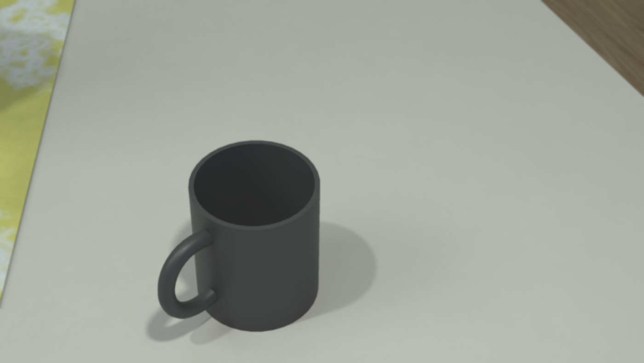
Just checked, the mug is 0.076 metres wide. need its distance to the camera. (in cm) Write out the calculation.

Physical span ≈ 7.6 cm (given)
Edges: (191, 223), (318, 247)
Span in the image = √((318 − 191)² + (247 − 223)²) = 129 px
Focal length ≈ 1150 px
Depth = focal length × physical span ÷ span in the image = 1150 × 7.6 ÷ 129 = 67.8 cm
